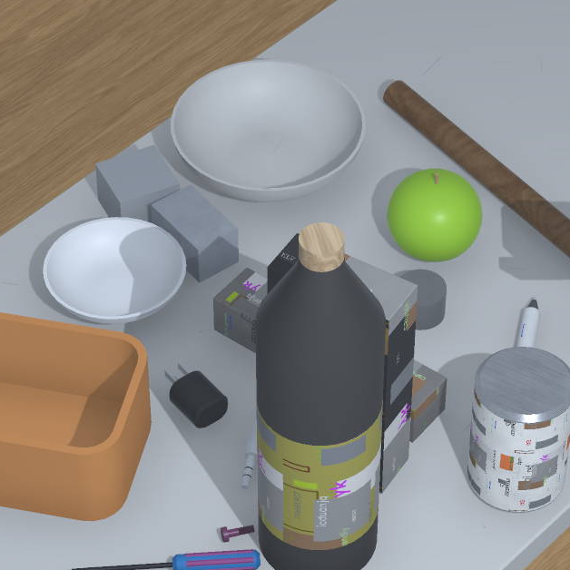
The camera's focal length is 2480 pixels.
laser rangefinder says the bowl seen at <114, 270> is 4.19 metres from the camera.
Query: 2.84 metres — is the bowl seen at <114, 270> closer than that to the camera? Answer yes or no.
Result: no
